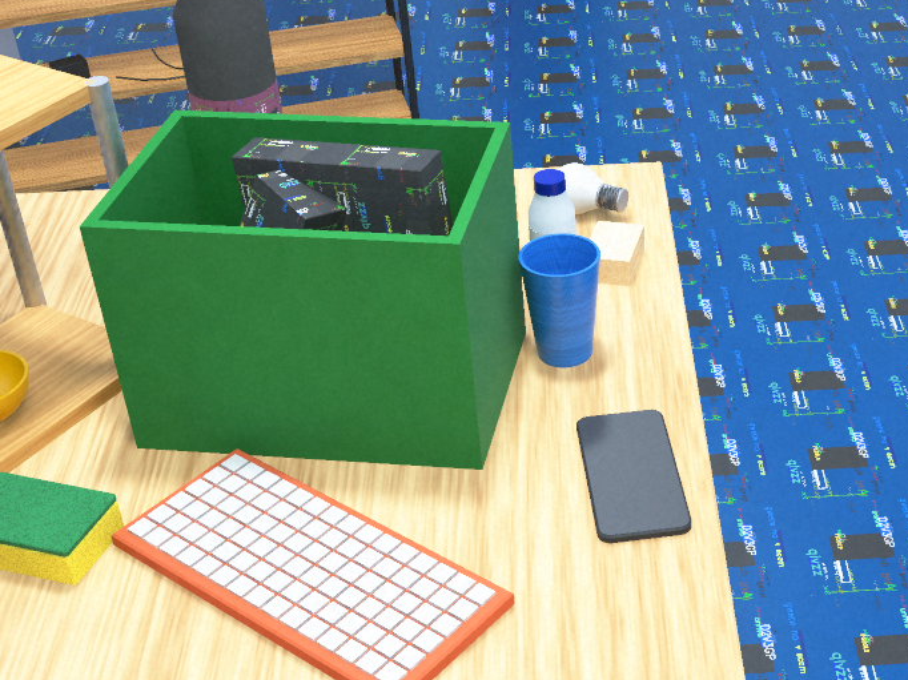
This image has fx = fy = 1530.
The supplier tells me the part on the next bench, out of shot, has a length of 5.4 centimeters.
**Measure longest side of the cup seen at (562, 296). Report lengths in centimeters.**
12 centimeters

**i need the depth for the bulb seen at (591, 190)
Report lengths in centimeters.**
158.3 centimeters

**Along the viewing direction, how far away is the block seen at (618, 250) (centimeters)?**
150 centimeters

